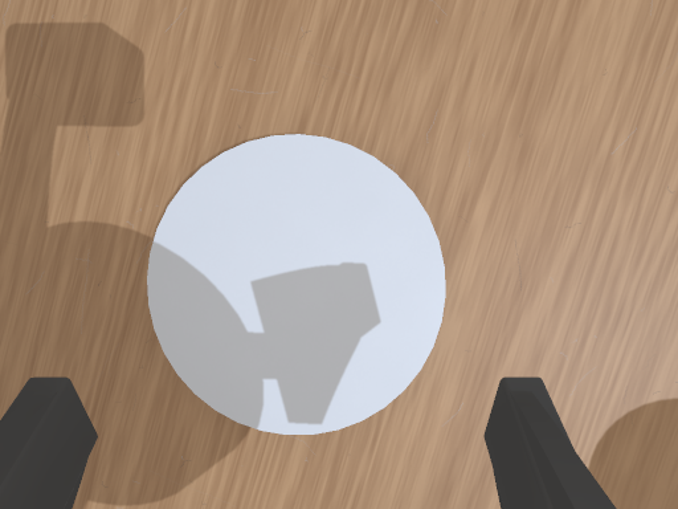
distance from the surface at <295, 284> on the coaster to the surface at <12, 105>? 12 cm.
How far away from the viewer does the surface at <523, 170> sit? 15.2 cm.
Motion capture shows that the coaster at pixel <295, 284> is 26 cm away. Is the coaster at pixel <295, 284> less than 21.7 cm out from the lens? No.
